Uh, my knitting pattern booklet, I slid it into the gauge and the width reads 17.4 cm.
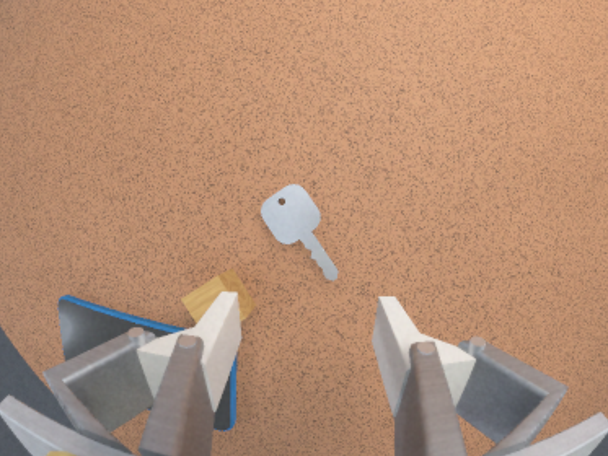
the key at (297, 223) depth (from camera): 15.8 cm
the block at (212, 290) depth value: 14 cm
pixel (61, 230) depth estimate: 17.3 cm
